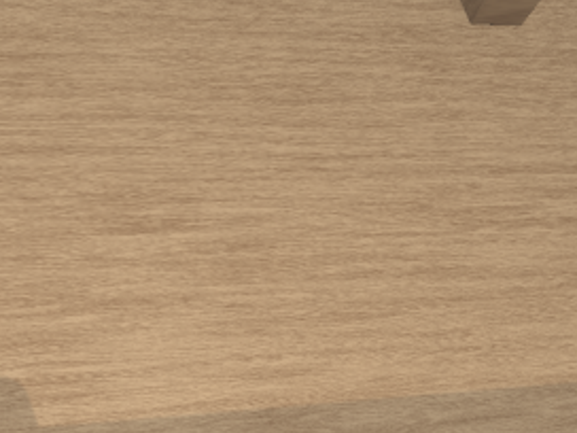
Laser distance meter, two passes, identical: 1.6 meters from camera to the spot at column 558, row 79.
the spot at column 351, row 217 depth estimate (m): 1.25
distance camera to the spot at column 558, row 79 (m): 1.6
